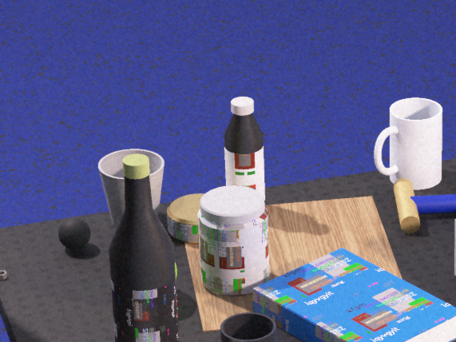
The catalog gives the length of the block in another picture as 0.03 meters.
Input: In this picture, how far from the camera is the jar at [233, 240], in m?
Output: 2.99
